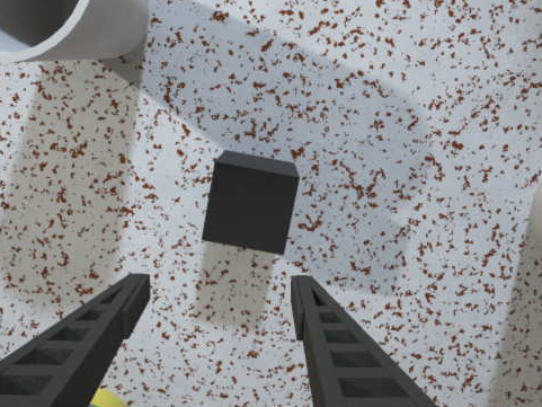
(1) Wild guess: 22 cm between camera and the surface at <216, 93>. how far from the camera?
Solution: 25.3 cm
